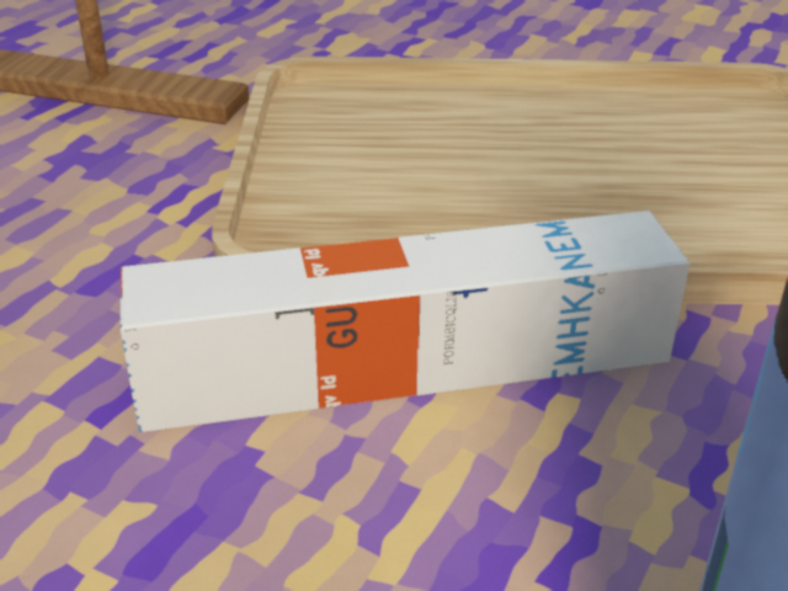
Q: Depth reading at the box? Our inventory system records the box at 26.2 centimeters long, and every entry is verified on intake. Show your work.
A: Real size = 26.2 cm (given)
Edges: (124, 350), (686, 280)
Apparent size = √((686 - 124)² + (350 - 280)²) = 566 px
Focal length ≈ 1060 px
Depth = focal length × real size / apparent size = 1060 × 26.2 / 566 = 49.1 cm
